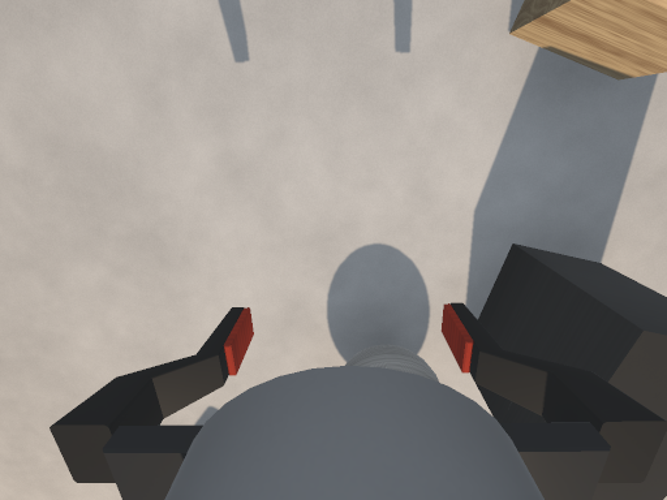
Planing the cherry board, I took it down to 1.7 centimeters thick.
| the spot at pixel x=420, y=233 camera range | 19.1 centimeters |
